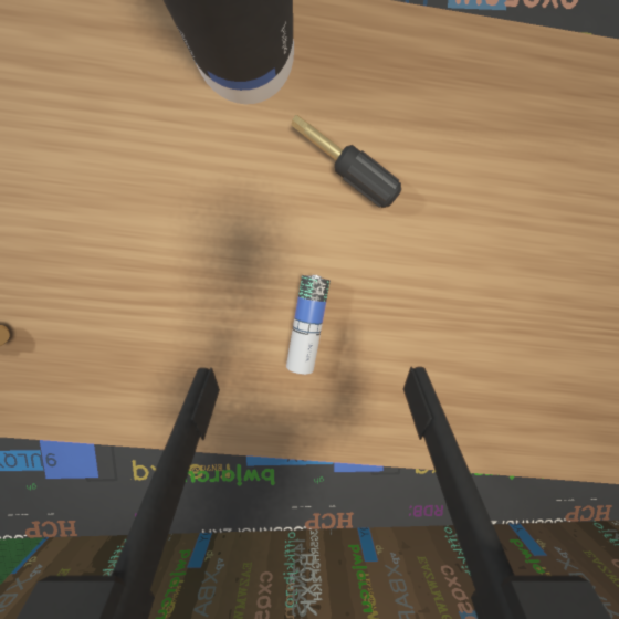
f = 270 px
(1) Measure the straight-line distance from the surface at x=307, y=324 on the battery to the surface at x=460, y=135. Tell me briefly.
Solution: Looks like 173 mm.
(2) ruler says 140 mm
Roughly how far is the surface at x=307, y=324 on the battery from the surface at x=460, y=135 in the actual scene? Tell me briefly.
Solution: 140 mm
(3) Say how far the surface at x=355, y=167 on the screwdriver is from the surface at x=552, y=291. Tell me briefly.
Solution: Straight line: 149 mm.
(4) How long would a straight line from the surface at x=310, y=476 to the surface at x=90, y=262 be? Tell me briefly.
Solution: Straight line: 197 mm.
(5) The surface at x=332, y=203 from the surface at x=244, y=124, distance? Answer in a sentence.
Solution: I get 65 mm.
